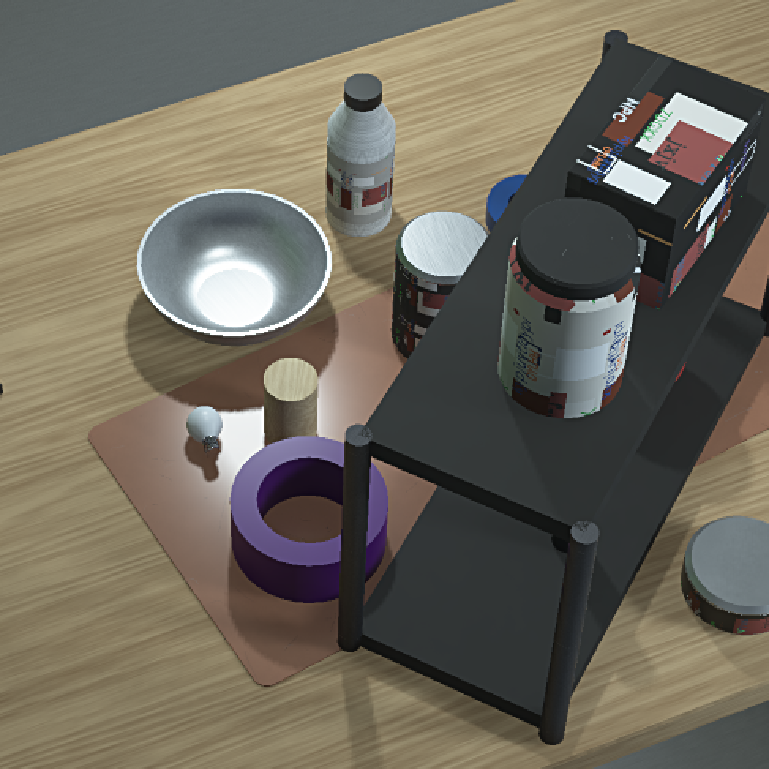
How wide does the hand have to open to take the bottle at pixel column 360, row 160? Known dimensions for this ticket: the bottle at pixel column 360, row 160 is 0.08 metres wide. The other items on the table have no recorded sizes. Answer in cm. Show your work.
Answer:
Actual size ≈ 8.0 cm (as stated)
There's nothing to calculate: the width is 8.0 cm.
